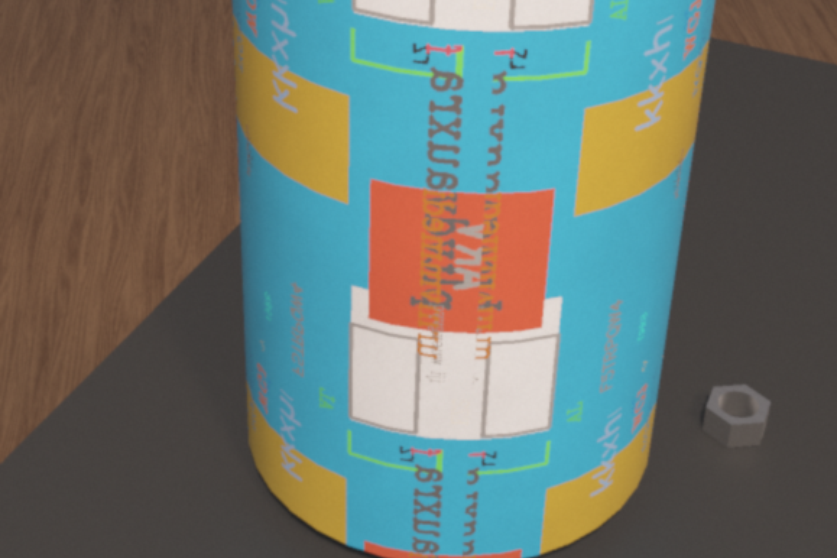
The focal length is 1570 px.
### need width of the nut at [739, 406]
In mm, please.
13mm

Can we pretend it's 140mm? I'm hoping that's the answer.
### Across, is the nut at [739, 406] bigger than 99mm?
no

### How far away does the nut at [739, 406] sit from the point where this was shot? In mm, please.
349mm

